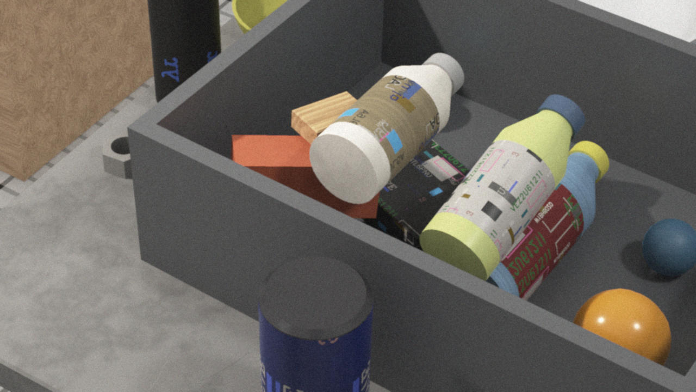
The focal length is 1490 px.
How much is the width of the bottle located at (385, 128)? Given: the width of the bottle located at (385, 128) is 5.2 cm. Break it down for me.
Physical size = 5.2 cm (from the question)
No estimate is needed, so the answer is 5.2 cm.
